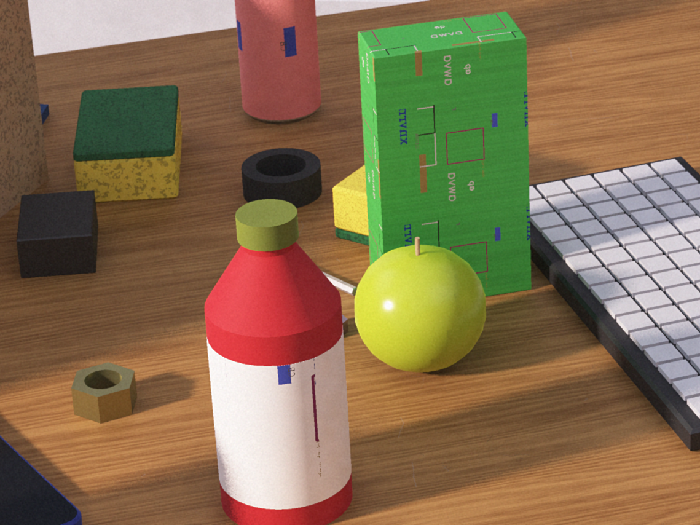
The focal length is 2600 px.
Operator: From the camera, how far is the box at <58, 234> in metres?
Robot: Close to 1.55 m.
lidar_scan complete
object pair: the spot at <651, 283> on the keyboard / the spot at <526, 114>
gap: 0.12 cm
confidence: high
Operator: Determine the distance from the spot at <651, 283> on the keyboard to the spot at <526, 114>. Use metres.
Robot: About 0.12 m, going by the photo. Is 0.12 cm a typo?
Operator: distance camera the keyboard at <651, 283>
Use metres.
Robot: The depth is 1.48 m.
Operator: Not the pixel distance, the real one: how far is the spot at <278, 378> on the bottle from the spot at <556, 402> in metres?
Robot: About 0.2 m, straight-line.
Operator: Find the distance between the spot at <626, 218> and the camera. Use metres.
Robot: Roughly 1.55 m from the viewpoint.
